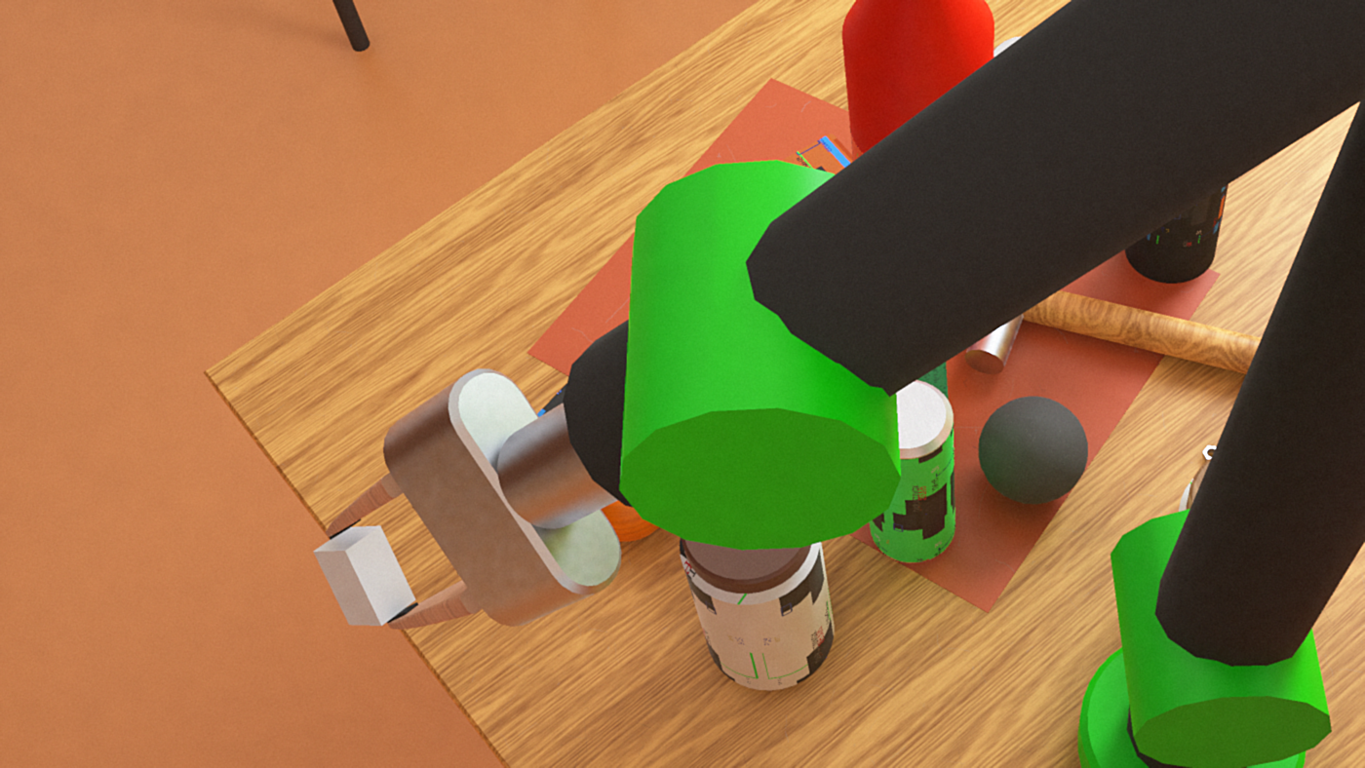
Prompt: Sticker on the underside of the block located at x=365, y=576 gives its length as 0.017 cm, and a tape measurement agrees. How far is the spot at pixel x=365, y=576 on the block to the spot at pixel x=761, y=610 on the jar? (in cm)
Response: Approximately 23.6 cm.

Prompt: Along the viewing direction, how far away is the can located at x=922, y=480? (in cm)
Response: It's 96.5 cm away.

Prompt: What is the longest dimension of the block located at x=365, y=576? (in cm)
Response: It looks closer to 4.7 cm, so I'd double-check that 0.017 cm.

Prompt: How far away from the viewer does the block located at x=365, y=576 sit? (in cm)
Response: Looks like 79 cm.

